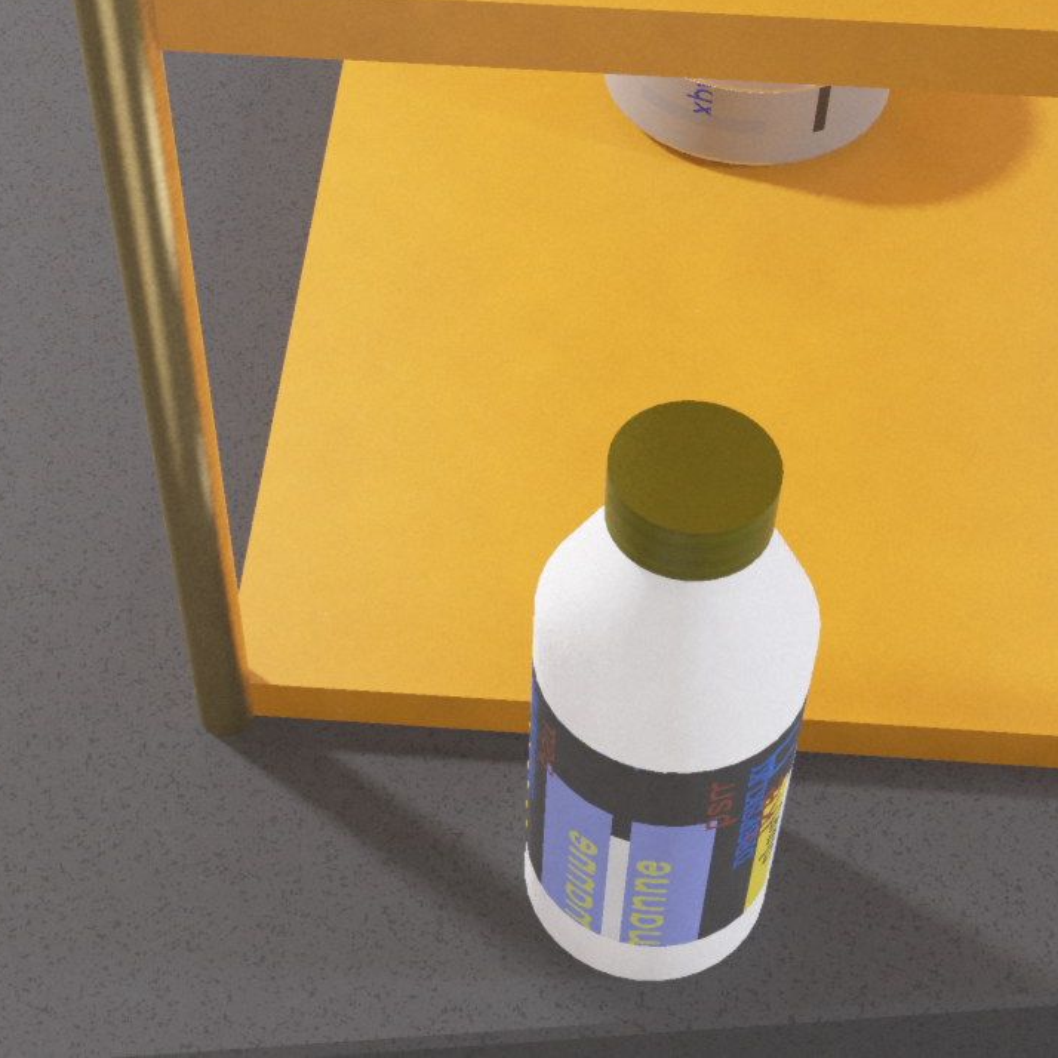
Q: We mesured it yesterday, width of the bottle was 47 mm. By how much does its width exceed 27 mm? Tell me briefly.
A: Going by the figure you gave, it's 20 mm.
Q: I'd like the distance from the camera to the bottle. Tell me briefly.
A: That's 335 mm.
